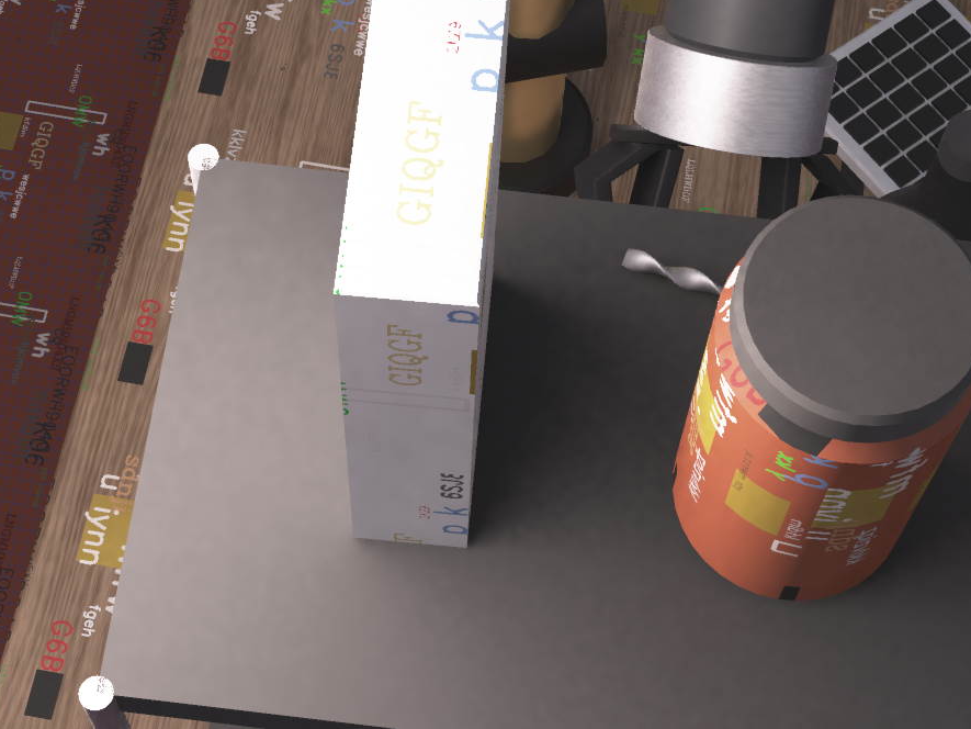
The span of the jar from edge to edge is 7cm.
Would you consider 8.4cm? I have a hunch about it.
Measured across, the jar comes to 7cm.
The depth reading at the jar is 54.4cm.
